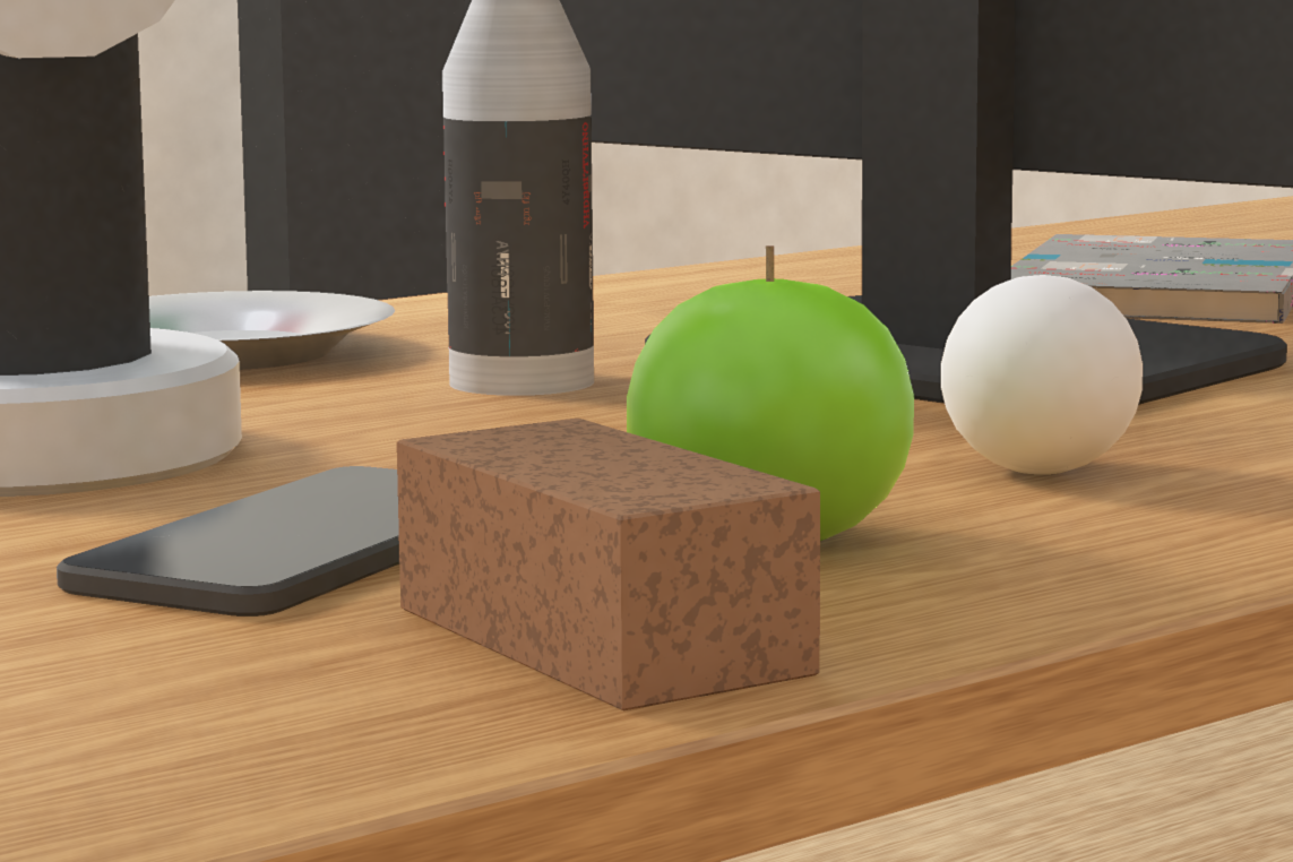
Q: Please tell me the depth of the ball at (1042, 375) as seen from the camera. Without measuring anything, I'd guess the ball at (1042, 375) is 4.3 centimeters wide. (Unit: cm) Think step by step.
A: Actual size ≈ 6.3 cm
Endpoints: (941, 375), (1141, 375)
Size in the image = 1141 − 941 = 200 px
Focal length ≈ 2760 px
Depth = focal length × actual size ÷ size in the image = 2760 × 6.3 ÷ 200 = 86.9 cm
